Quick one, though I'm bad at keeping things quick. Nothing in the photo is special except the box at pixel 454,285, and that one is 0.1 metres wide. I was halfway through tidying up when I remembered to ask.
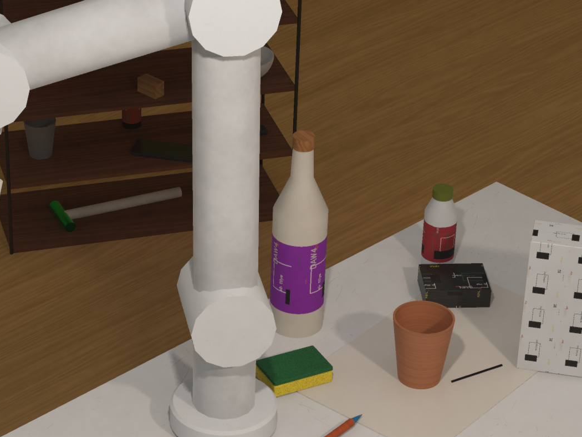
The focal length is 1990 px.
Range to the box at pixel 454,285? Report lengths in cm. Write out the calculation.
True size ≈ 10.0 cm, as given
Edges: (419, 286), (489, 285)
Size in pixels = √((489 − 419)² + (286 − 285)²) = 70 px
Depth = focal length × true size / size in pixels = 1990 × 10.0 / 70 = 284.3 cm
